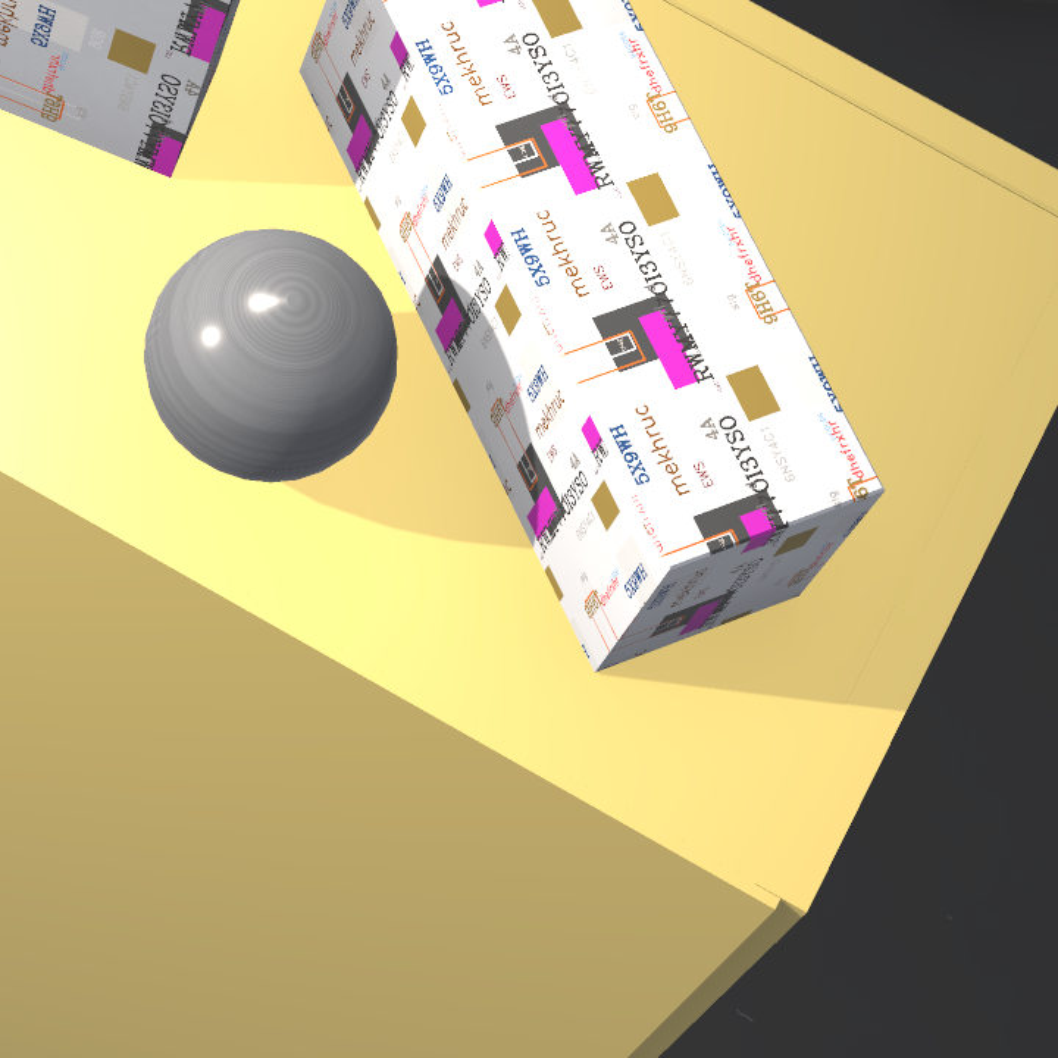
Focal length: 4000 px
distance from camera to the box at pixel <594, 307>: 102.4 cm
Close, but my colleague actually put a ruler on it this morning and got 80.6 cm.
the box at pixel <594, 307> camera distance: 80.6 cm
